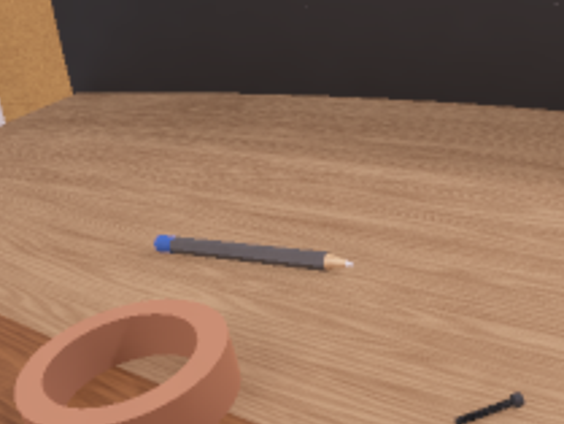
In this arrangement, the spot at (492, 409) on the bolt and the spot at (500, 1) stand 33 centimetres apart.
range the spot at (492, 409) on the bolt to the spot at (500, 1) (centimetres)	33
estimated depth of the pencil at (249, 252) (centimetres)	35
